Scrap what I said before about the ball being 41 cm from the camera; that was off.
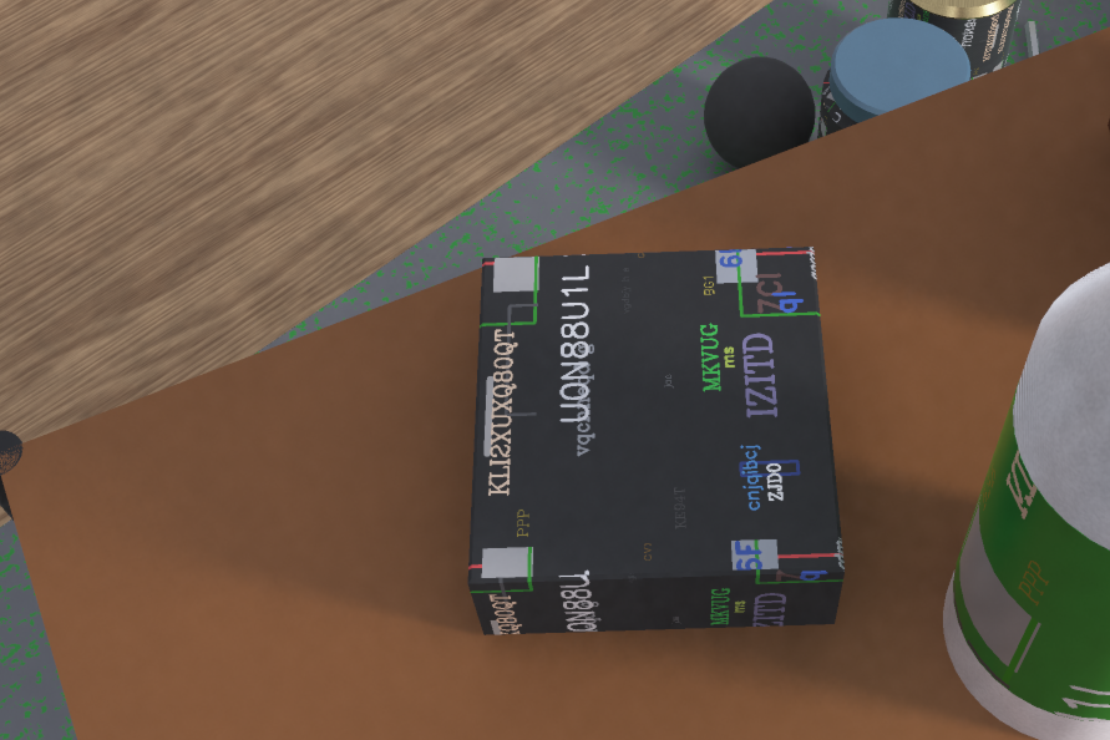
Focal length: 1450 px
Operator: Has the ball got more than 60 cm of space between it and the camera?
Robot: Yep
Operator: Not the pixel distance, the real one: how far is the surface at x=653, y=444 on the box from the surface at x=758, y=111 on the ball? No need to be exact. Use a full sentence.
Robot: The distance from the surface at x=653, y=444 on the box to the surface at x=758, y=111 on the ball is 57 cm.
